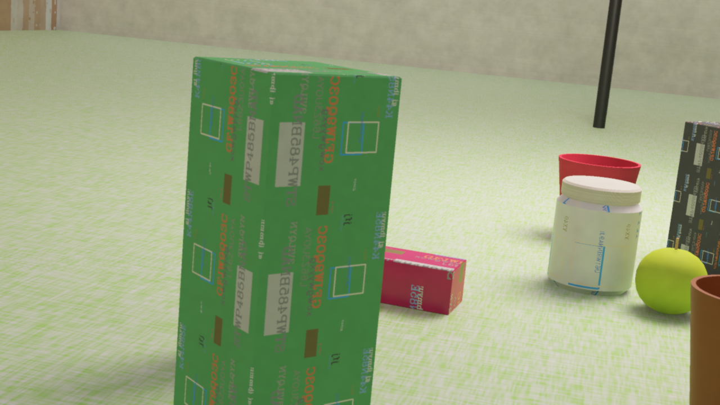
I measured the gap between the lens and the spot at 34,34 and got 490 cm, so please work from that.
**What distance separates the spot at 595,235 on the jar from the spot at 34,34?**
425.7 cm

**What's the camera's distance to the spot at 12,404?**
72.7 cm

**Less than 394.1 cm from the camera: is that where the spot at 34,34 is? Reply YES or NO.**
NO

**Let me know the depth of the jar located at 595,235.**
113.6 cm

